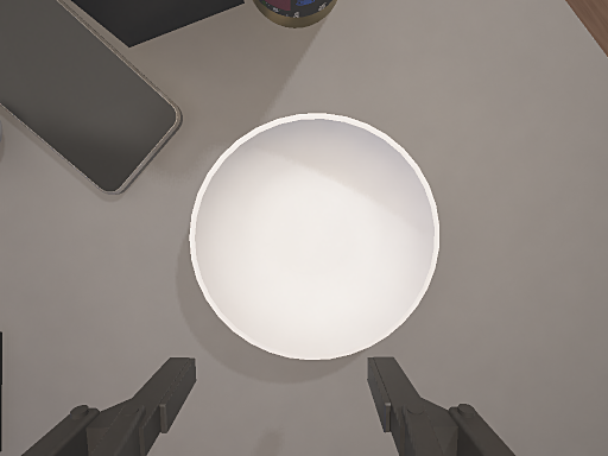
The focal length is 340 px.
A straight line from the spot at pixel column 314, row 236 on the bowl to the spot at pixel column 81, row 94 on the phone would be 17.2 cm long.
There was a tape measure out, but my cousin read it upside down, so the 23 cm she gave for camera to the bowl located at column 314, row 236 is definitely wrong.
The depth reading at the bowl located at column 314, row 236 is 23.5 cm.
